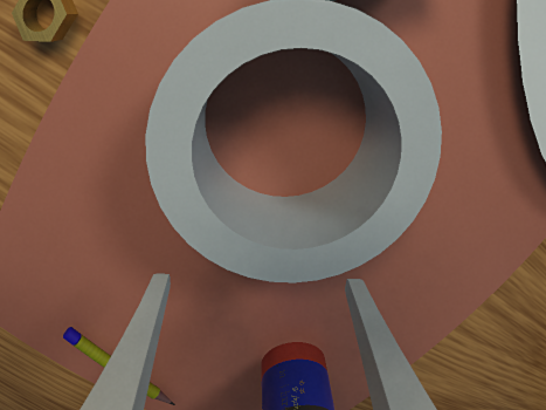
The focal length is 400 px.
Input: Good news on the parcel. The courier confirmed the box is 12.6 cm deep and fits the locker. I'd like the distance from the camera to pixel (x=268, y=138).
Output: 18.6 cm
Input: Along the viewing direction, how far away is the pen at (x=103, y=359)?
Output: 23.7 cm
